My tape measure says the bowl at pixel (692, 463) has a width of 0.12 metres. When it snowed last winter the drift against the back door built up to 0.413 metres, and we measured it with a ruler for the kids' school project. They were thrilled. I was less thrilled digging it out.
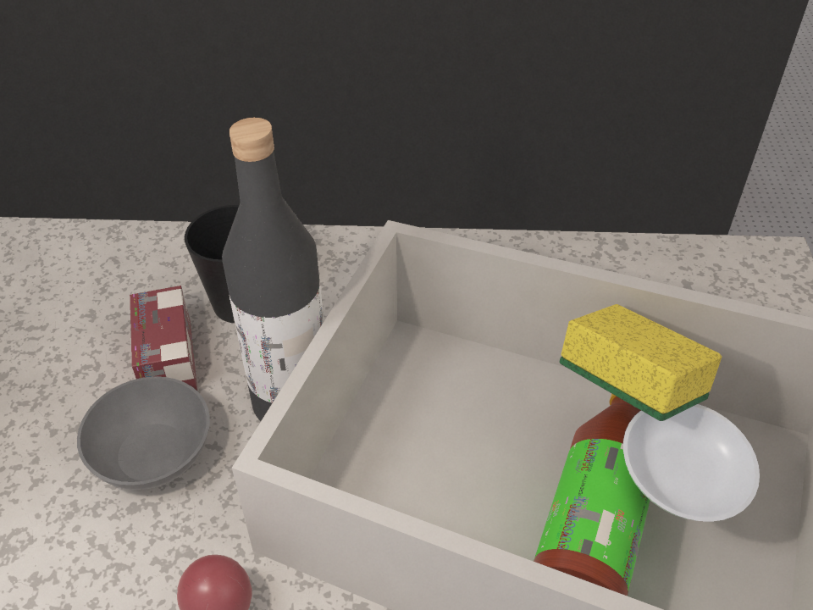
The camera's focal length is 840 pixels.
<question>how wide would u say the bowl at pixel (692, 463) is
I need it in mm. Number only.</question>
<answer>120</answer>
